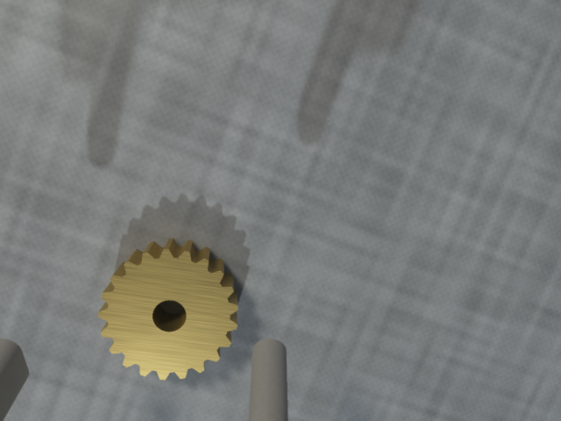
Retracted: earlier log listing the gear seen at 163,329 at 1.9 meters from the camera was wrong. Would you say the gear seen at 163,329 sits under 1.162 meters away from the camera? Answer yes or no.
yes

